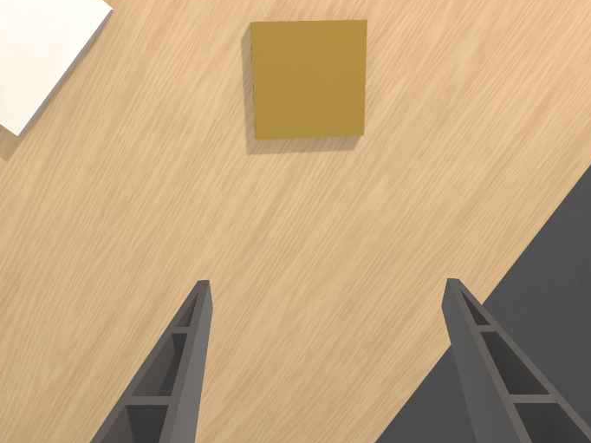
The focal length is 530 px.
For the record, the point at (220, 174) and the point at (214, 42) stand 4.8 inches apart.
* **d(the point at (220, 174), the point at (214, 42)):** 4.8 inches
